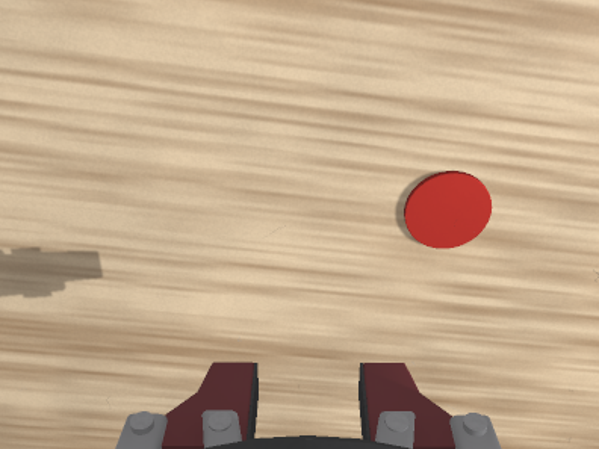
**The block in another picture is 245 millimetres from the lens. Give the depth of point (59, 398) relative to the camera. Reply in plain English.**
The depth of point (59, 398) is 224 millimetres.

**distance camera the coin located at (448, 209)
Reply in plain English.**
The depth at the coin located at (448, 209) is 186 millimetres.

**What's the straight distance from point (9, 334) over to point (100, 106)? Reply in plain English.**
In the real scene, point (9, 334) and point (100, 106) are separated by 87 millimetres, point to point.

